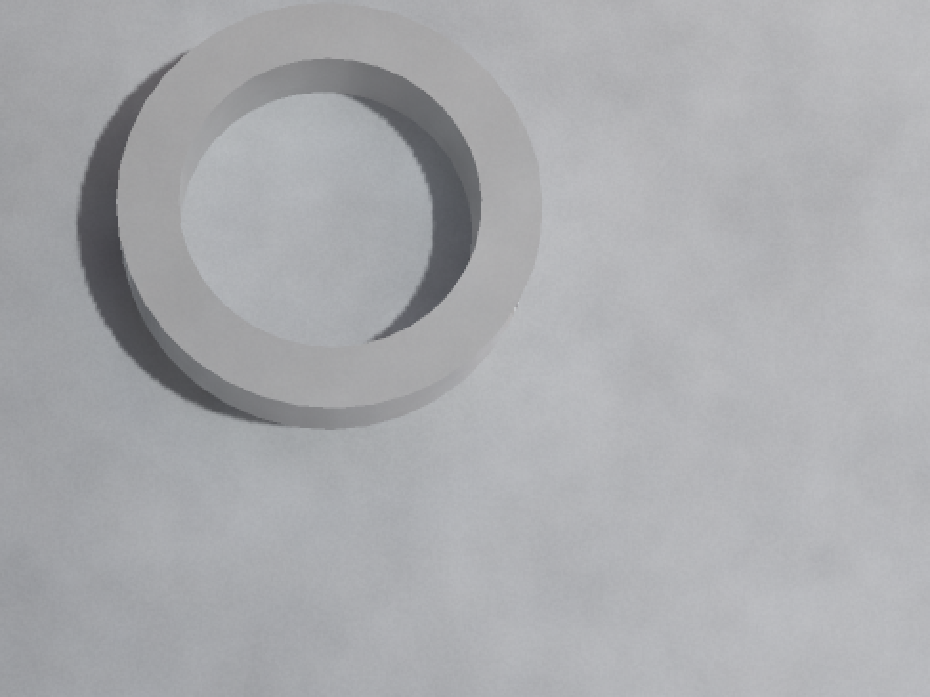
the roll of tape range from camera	58.8 cm.
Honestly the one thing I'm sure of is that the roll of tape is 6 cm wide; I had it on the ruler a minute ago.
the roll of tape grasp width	6 cm.
